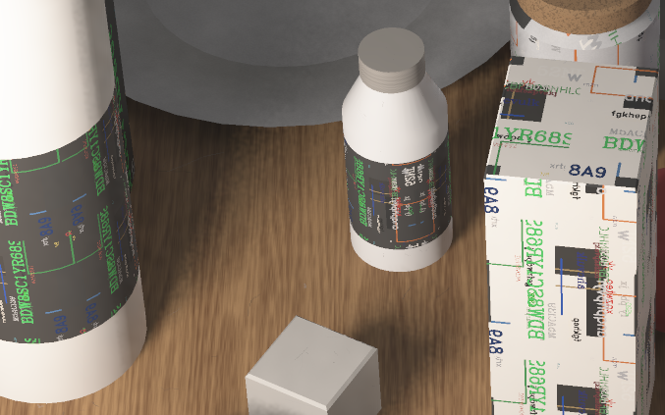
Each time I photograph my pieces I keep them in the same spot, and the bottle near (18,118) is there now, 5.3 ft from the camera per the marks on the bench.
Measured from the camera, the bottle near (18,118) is 5.3 ft away.
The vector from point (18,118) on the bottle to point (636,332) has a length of 1 ft.
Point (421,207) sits 5.8 ft from the camera.
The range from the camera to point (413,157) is 5.7 ft.
